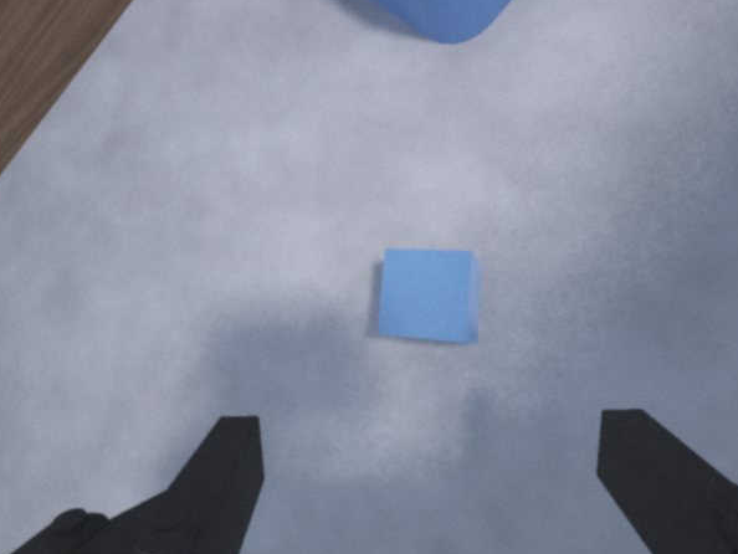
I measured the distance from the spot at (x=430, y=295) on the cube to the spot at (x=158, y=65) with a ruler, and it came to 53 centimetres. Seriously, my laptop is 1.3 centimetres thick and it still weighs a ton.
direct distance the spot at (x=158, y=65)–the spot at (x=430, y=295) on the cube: 53 centimetres
